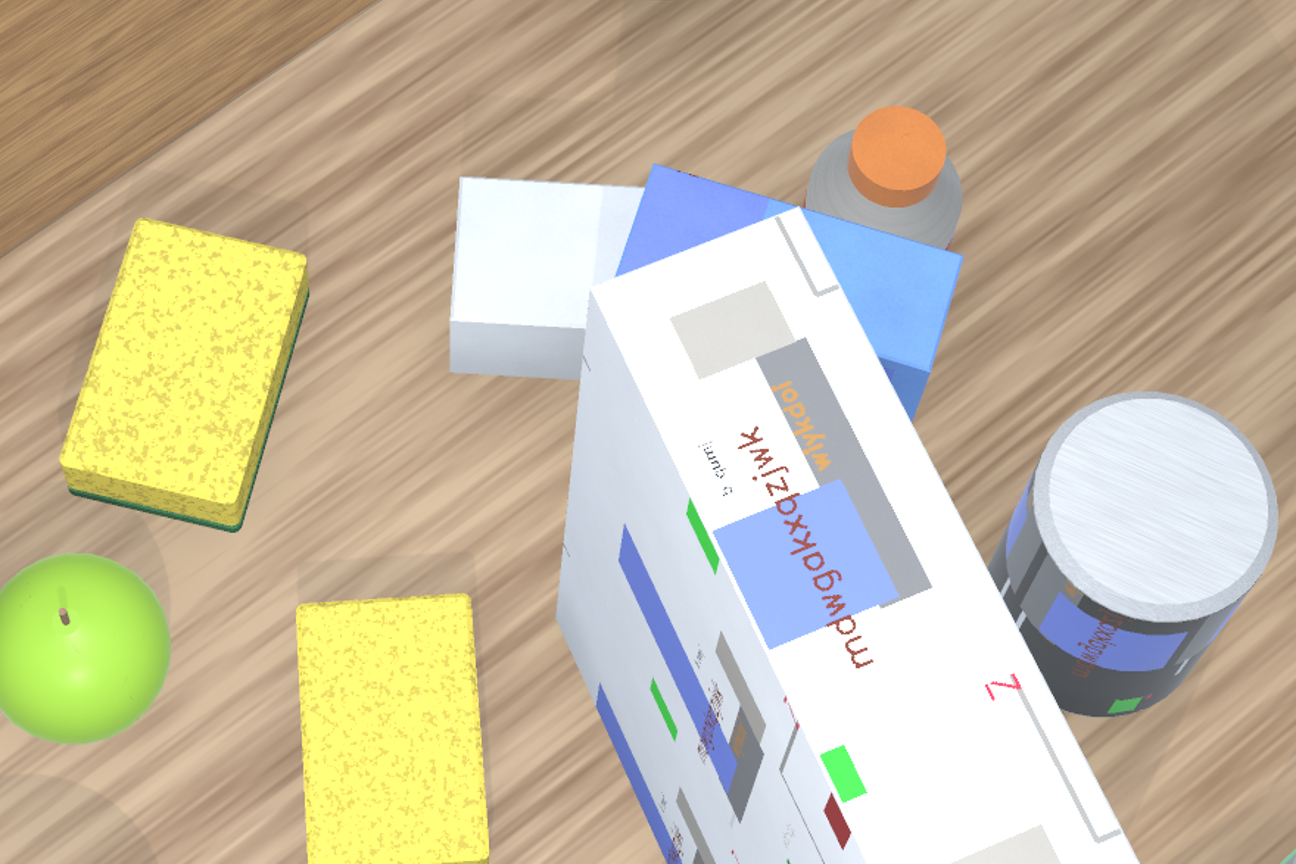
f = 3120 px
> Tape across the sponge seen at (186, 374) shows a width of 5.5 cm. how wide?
5.5 cm
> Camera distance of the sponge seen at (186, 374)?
89.9 cm.
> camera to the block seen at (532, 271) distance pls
Depth: 89.9 cm.
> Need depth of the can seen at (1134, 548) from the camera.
It's 80.7 cm away.
